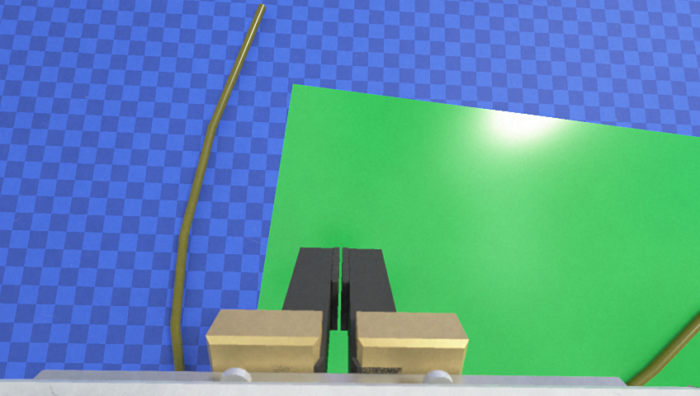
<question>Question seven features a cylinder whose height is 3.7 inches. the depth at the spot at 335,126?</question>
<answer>6.8 inches</answer>
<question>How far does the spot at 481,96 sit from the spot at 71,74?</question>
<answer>9.4 inches</answer>
